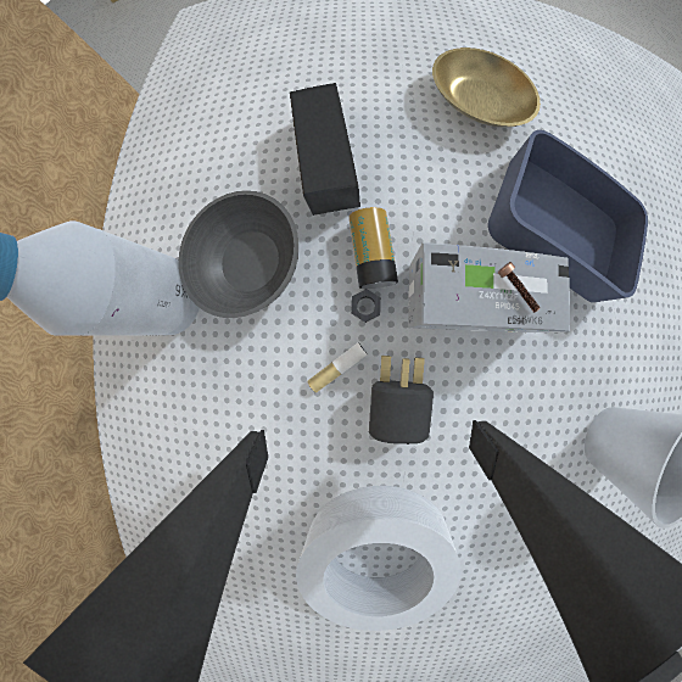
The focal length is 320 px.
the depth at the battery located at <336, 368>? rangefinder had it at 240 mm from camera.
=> 240 mm.
